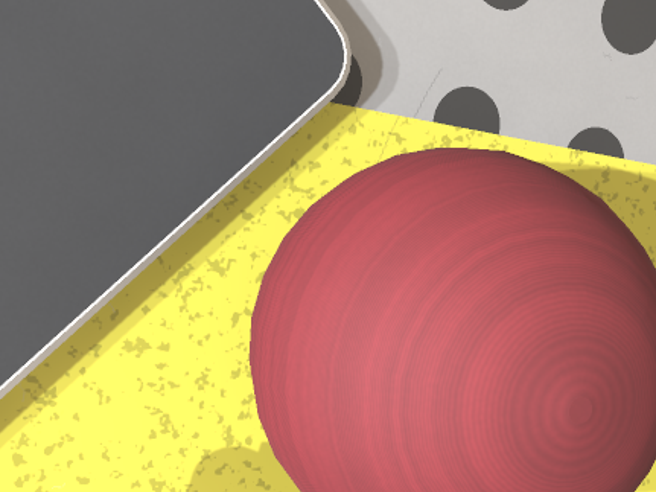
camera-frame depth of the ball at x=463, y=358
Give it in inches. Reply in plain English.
In camera coordinates, the ball at x=463, y=358 has a depth of 4.6 in.
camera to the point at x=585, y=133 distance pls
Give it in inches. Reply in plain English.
The point at x=585, y=133 sits 7.6 in from the camera.
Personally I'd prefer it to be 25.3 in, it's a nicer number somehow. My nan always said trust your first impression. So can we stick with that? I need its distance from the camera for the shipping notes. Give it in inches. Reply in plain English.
The point at x=585, y=133 is at a depth of 7.6 in.
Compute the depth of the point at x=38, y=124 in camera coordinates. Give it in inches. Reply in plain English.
The camera sees the point at x=38, y=124 at a depth of 5.8 in.
